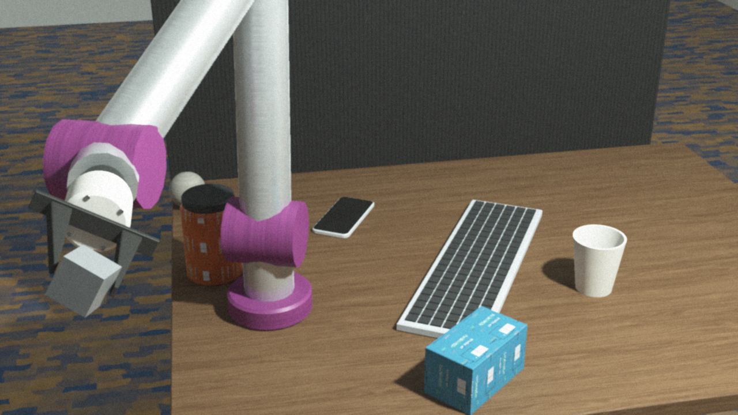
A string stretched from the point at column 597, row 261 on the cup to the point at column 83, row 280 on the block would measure 84.7cm.
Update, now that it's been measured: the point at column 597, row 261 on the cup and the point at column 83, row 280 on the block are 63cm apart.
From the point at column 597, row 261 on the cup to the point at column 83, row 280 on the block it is 63cm.
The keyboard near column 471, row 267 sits 108.7cm from the camera.
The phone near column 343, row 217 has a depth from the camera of 121.9cm.
